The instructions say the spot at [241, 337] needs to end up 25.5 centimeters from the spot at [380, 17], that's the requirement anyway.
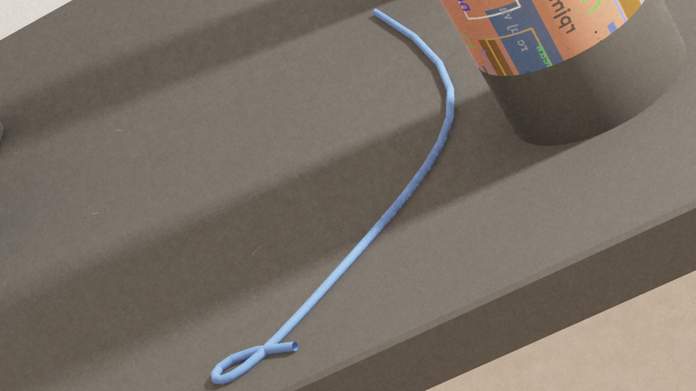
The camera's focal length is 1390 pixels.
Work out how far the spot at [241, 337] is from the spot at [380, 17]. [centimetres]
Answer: 29.3
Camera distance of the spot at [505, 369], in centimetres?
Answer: 158.4
